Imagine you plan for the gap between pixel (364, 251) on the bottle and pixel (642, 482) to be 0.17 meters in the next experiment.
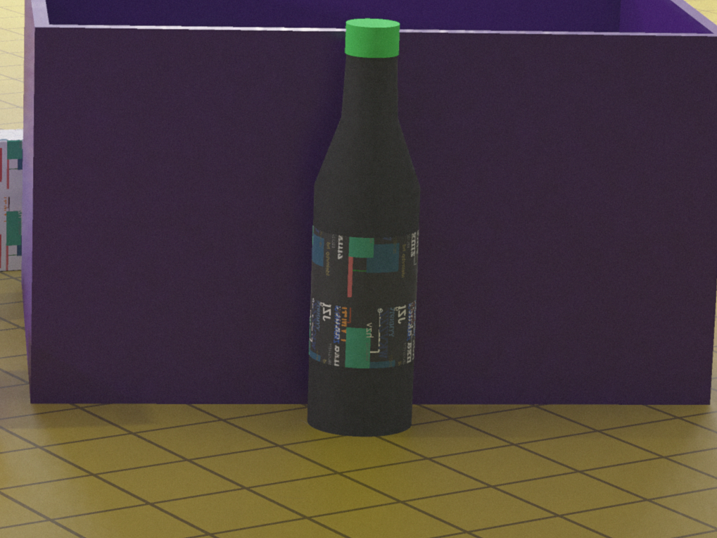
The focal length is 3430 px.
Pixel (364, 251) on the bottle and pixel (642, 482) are 0.2 meters apart.
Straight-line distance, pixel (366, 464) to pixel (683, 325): 0.24 meters.
